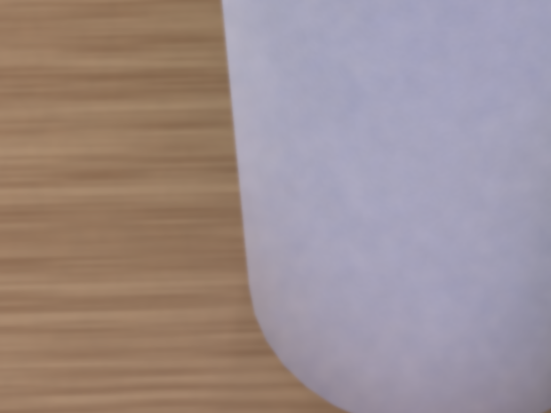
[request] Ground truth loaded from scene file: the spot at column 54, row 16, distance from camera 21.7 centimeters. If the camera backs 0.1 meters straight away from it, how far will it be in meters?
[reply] 0.317
